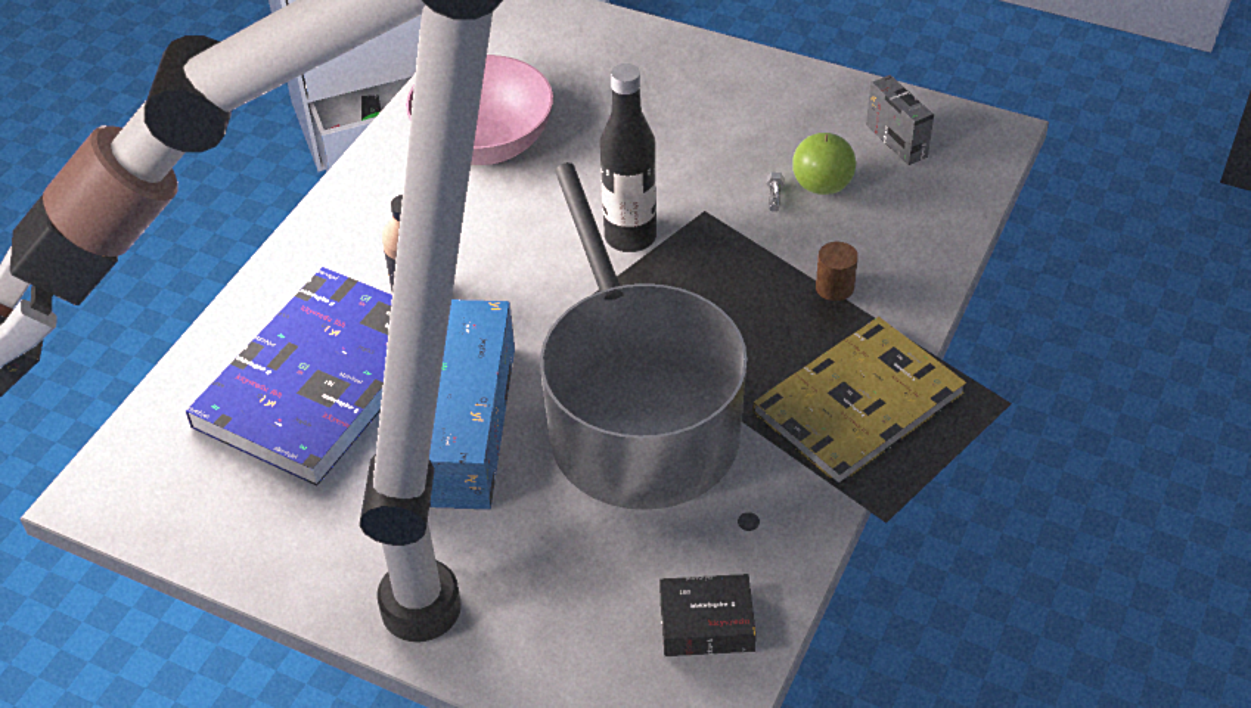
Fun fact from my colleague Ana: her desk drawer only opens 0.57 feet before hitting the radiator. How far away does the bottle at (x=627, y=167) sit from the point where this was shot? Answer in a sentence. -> The scene depth at the bottle at (x=627, y=167) is 5.7 feet.
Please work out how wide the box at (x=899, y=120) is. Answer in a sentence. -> The width across the box at (x=899, y=120) works out to 0.3 feet.
